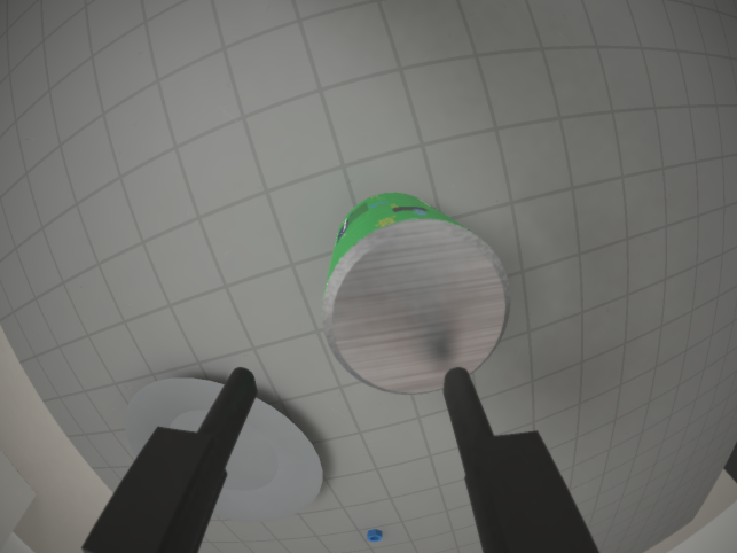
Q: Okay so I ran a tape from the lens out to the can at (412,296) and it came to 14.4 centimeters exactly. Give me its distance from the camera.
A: 14.4 centimeters.
